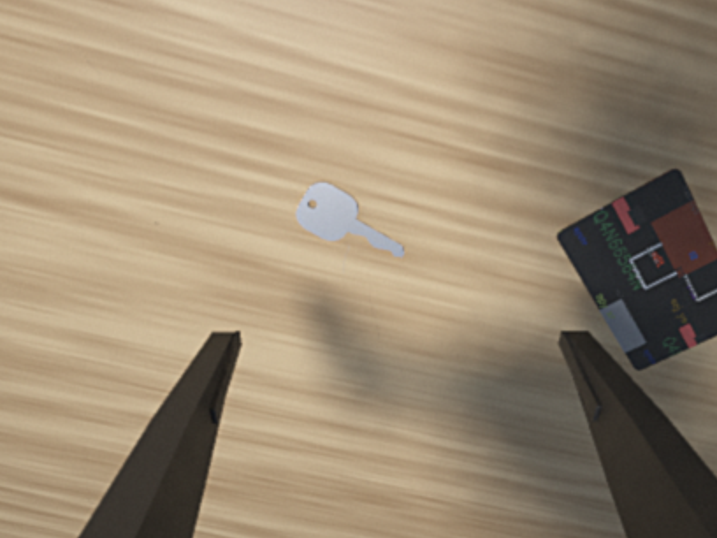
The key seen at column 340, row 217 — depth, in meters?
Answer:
approx. 0.234 metres
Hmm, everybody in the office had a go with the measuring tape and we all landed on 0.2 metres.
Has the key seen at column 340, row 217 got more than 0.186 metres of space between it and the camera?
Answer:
yes
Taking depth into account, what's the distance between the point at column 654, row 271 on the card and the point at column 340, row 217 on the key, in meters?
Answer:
approx. 0.117 metres
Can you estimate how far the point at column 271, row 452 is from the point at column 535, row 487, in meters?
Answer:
approx. 0.123 metres
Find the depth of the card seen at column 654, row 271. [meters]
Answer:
approx. 0.201 metres
